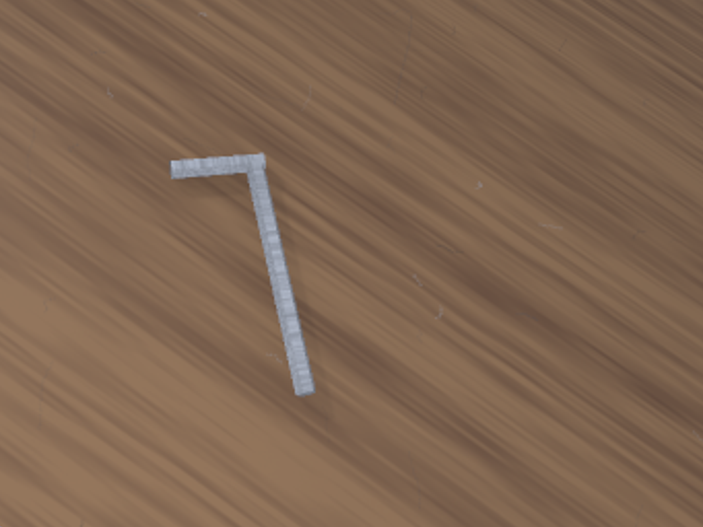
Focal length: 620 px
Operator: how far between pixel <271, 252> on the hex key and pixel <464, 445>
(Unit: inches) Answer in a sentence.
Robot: Pixel <271, 252> on the hex key and pixel <464, 445> are 2.7 in apart.
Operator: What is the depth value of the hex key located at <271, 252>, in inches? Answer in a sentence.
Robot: The distance from the camera to the hex key located at <271, 252> is 6.1 in.
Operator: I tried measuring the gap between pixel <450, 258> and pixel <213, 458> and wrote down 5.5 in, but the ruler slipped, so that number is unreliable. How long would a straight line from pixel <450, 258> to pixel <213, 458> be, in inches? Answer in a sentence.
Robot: The distance from pixel <450, 258> to pixel <213, 458> is 3.3 in.
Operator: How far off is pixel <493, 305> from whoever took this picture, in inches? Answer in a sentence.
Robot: Measured from the camera, pixel <493, 305> is 6.9 in away.
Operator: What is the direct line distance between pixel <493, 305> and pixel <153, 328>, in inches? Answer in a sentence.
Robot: A straight line from pixel <493, 305> to pixel <153, 328> would be 3.5 in long.
